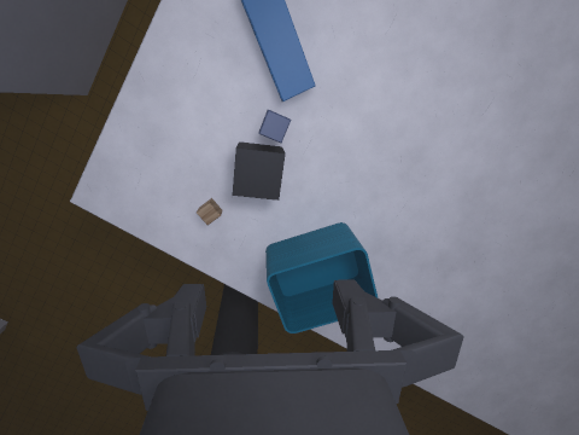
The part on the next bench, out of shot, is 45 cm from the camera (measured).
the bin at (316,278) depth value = 51.2 cm
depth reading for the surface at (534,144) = 46.8 cm
